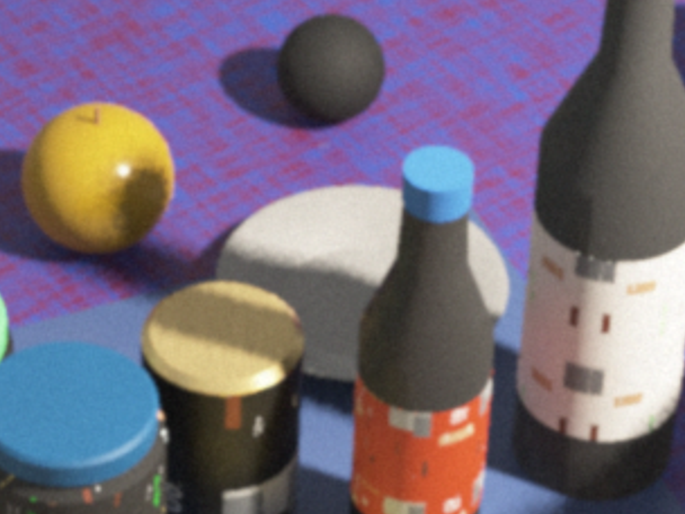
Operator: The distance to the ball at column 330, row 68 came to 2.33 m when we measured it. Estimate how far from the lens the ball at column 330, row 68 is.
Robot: 2.33 m
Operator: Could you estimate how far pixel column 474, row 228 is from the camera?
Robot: approx. 2.28 m
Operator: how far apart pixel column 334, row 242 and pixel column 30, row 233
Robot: approx. 0.17 m
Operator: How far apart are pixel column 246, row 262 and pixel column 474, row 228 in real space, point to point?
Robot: approx. 0.13 m
